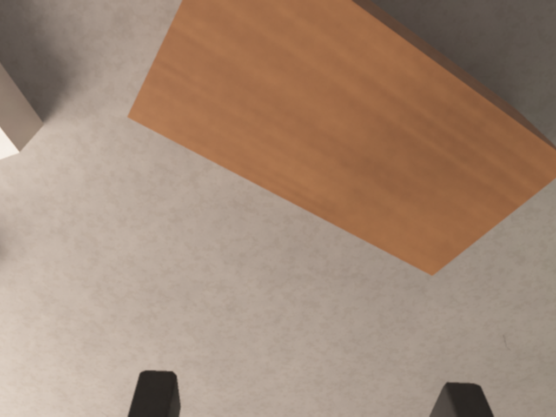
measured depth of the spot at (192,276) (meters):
0.2
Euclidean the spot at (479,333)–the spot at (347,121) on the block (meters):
0.167
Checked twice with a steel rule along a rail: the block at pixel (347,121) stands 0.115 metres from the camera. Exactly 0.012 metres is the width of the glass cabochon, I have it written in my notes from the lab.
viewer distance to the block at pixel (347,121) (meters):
0.115
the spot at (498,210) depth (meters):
0.135
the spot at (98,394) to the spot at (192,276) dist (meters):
0.126
